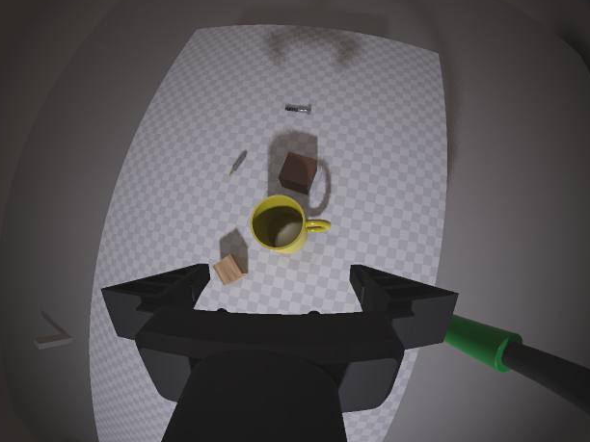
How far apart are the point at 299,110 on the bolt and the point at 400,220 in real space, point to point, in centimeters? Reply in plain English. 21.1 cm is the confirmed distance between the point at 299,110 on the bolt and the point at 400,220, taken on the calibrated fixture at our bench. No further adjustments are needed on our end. The answer is 21.1 cm.
